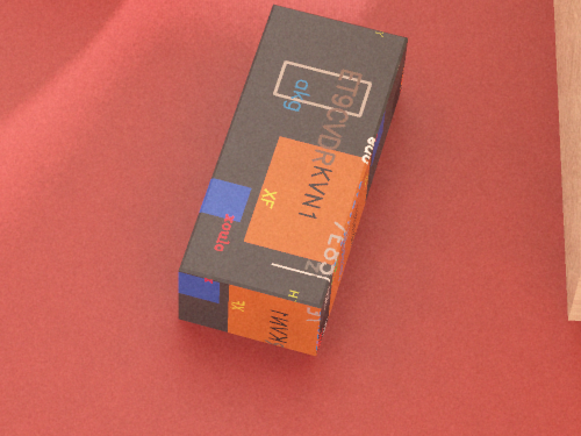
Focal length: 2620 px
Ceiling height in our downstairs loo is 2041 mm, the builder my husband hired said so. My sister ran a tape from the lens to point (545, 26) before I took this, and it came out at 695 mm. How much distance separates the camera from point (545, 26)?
The depth of point (545, 26) is 695 mm.
